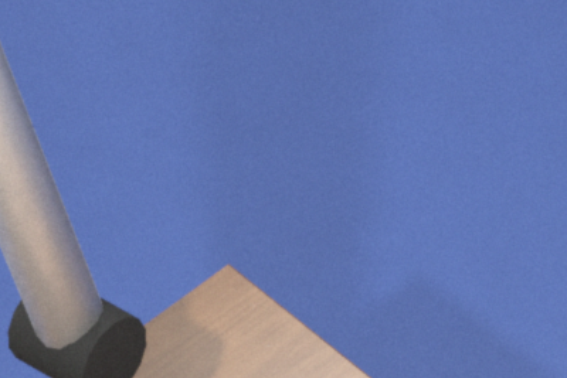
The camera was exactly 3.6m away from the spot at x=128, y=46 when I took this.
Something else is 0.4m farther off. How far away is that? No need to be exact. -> 4m
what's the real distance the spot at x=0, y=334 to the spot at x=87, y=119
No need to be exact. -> 0.2m
